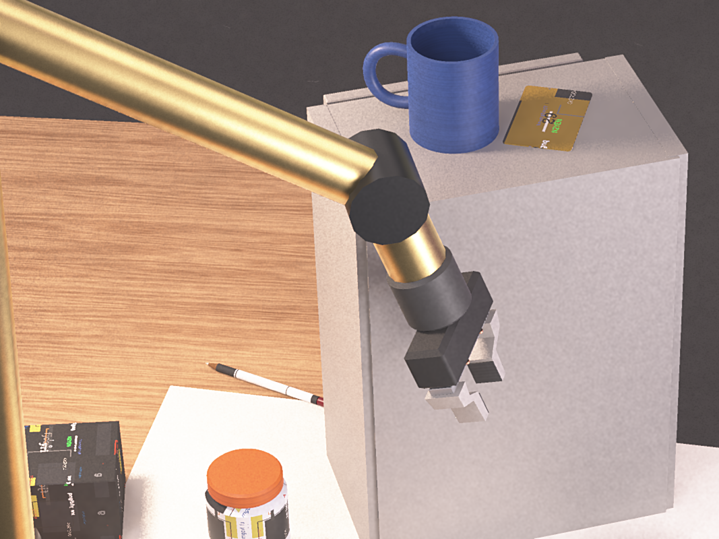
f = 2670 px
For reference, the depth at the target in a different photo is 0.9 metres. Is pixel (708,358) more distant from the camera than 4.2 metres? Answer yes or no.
No
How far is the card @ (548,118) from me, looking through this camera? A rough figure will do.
2.1 metres
